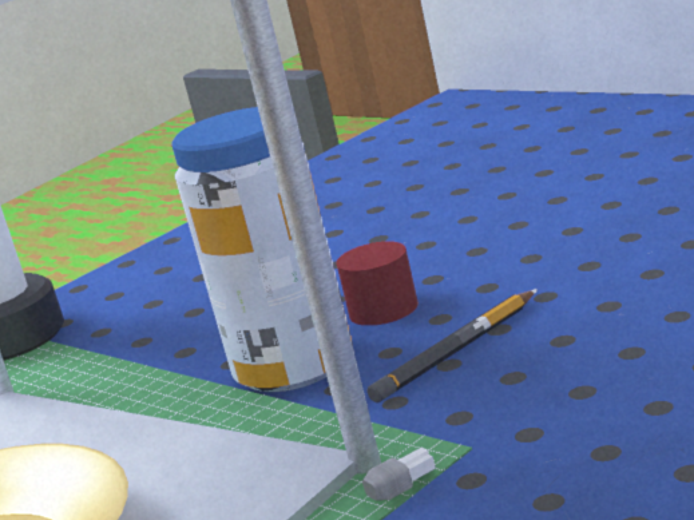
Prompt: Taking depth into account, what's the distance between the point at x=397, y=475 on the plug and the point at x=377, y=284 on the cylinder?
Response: 207 mm.

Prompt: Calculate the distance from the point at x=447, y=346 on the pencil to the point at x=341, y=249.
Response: 223 mm.

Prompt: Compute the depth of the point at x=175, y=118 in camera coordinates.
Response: 4677 mm.

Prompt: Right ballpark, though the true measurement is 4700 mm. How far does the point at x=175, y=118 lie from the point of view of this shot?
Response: 4700 mm.

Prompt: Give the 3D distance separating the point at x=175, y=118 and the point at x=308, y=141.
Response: 2558 mm.

